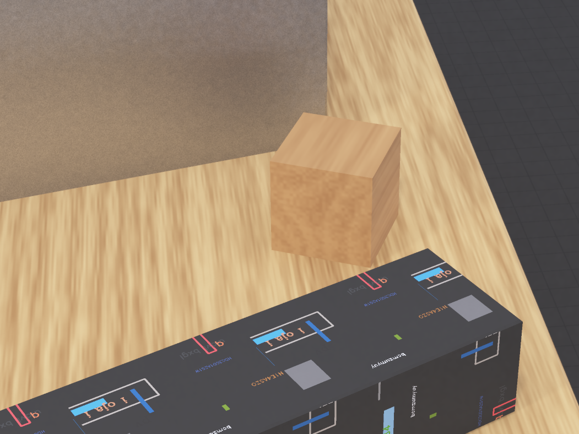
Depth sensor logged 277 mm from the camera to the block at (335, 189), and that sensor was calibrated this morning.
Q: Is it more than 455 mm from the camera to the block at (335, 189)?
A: No
